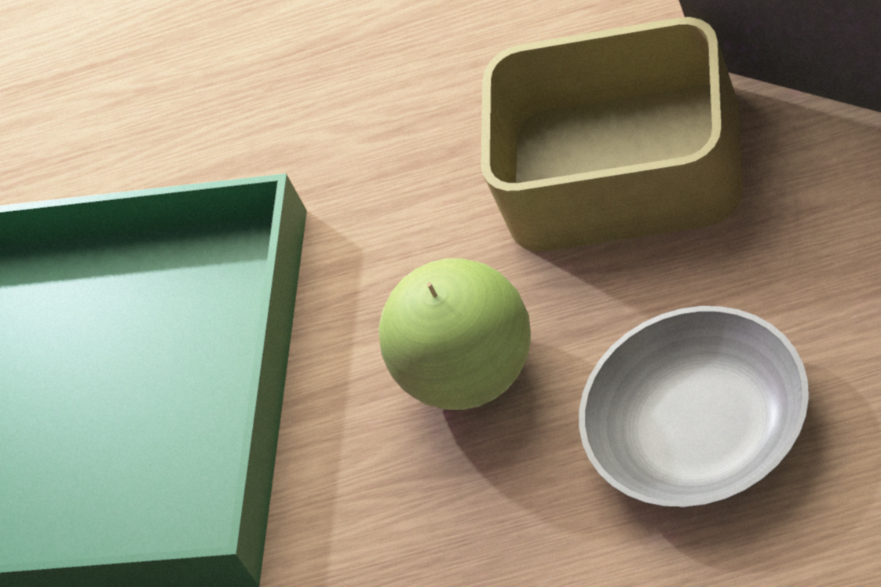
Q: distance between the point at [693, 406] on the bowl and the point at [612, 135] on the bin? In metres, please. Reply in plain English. About 0.18 m, straight-line.
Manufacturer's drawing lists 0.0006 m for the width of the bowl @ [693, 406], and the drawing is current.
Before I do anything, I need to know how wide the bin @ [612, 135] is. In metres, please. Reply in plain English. 0.14 m wide.
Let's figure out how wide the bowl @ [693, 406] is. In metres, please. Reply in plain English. 0.0006 m can't be right. It looks like about 0.11 m.
